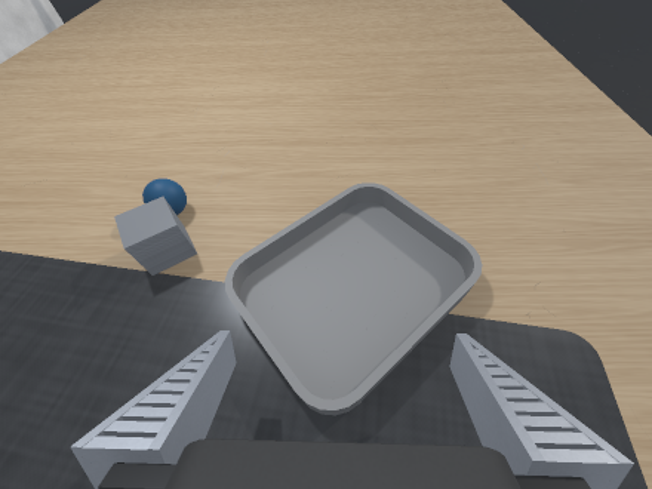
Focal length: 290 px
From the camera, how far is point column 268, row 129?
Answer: 0.27 metres.
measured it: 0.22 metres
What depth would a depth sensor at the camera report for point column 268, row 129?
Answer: 0.22 metres.
